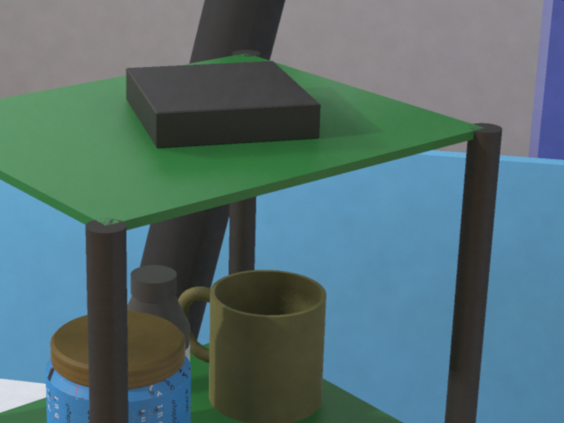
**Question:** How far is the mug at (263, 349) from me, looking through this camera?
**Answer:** about 926 millimetres

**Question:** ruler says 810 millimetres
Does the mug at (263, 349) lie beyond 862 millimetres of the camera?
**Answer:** no

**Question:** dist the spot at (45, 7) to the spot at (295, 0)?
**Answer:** about 803 millimetres

